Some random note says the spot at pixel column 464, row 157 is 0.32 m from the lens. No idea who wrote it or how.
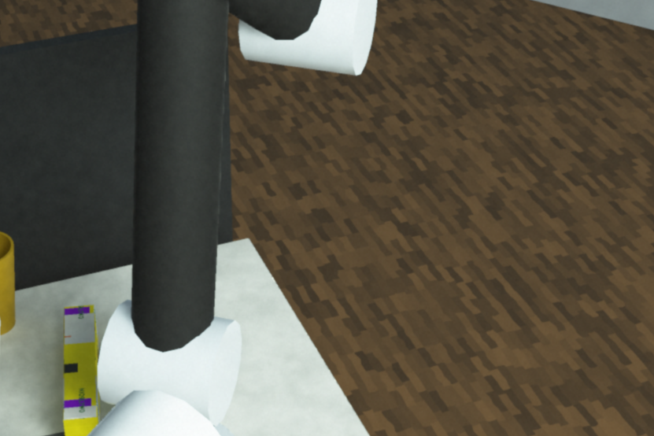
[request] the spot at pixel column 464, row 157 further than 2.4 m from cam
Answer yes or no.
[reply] Yes
